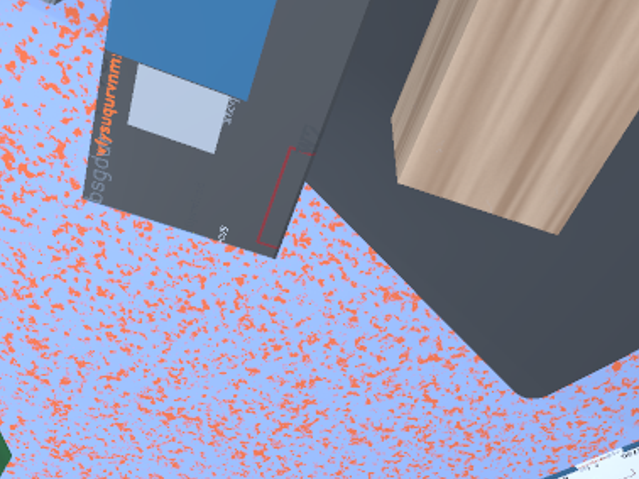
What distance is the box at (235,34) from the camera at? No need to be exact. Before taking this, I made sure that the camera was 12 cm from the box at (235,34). That's given as 12 cm.
